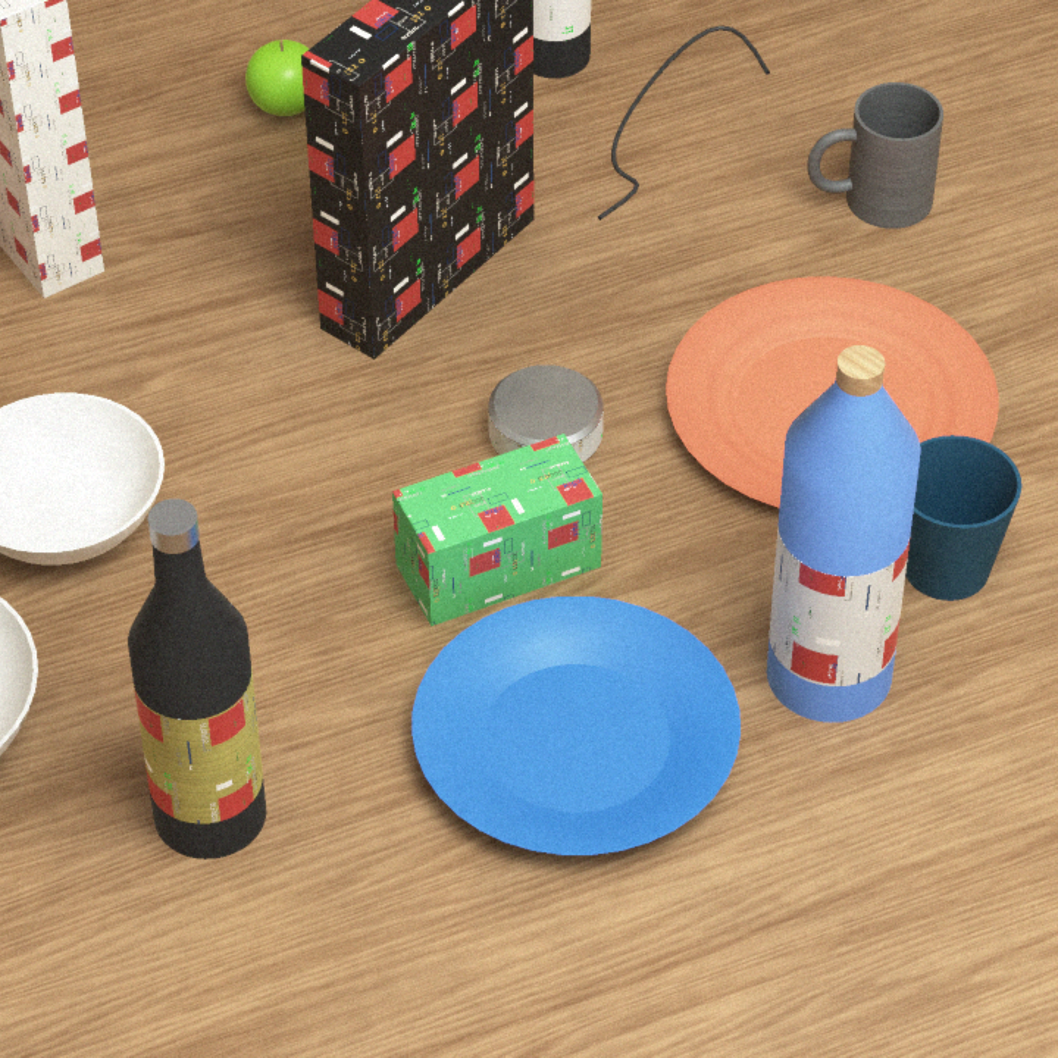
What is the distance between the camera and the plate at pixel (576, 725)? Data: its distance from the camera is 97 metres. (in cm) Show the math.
97 metres can't be right, so I'll go by the picture.
Real size: about 22.4 cm
Endpoints: (412, 725), (739, 725)
Size in the image = 739 - 412 = 327 px
Focal length: about 3290 px
Distance = focal length * real size / size in the image = 3290 * 22.4 / 327 = 225.4 cm
